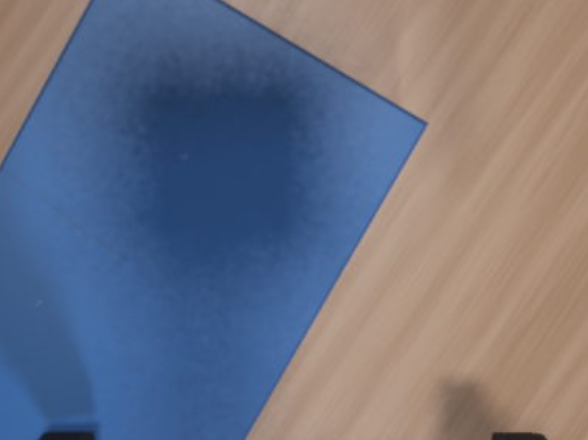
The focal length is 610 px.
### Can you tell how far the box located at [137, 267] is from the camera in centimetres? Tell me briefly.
11 centimetres or so.

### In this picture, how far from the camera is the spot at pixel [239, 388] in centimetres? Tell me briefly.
11.5 centimetres, roughly.

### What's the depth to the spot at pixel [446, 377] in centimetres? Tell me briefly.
Around 14.1 centimetres.

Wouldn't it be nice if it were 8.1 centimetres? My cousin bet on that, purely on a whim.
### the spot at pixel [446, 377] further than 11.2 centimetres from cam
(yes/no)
Yes

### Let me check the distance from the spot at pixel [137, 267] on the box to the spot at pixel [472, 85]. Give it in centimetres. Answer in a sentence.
It comes to 7.9 centimetres.

